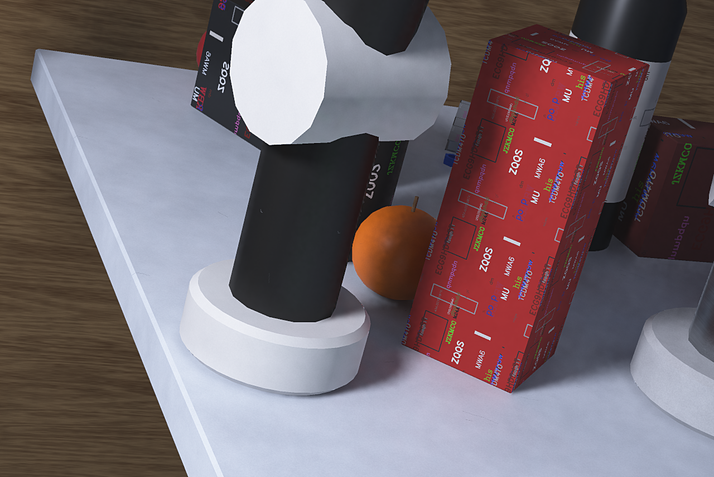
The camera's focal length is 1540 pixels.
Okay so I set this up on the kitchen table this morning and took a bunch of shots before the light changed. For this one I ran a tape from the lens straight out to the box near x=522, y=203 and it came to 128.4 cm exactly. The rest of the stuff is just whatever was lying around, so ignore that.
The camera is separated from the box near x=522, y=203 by 128.4 cm.
